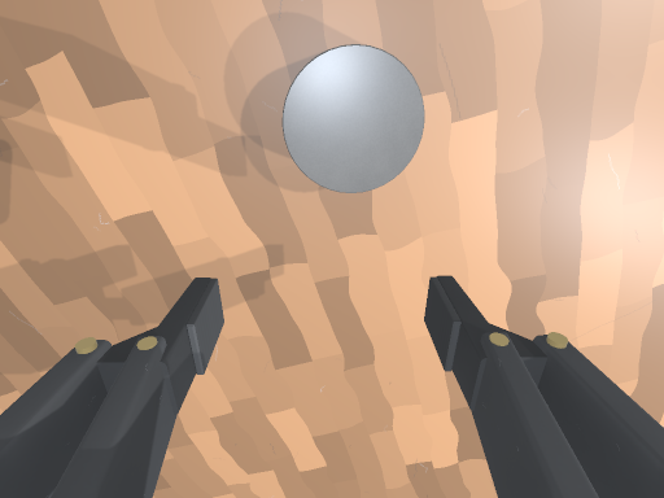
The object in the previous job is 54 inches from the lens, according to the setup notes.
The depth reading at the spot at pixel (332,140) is 6.1 inches.
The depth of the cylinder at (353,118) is 5.9 inches.
